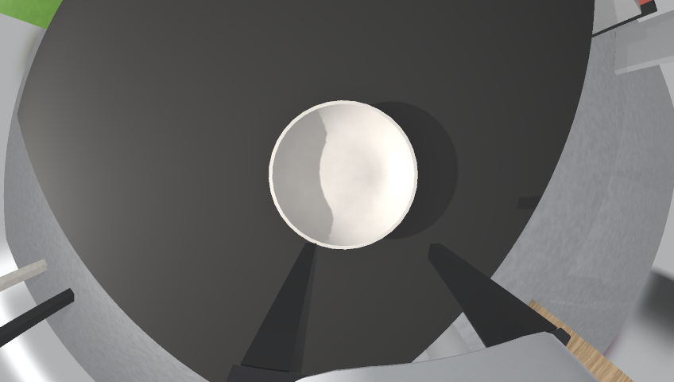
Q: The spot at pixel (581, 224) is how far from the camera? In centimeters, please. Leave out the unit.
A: 105.7
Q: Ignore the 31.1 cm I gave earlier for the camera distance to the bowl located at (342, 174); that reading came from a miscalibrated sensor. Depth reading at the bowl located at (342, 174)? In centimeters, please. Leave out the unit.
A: 21.3
